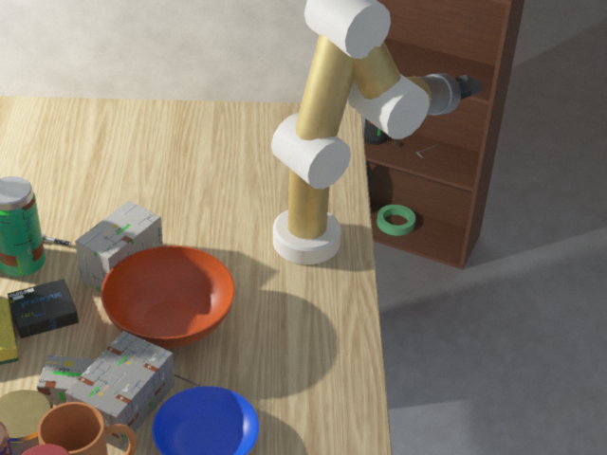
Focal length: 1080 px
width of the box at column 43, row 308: 0.08 m
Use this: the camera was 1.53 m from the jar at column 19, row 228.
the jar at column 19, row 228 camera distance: 1.53 m
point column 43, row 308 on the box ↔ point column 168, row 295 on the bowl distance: 0.18 m
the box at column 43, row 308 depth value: 1.51 m
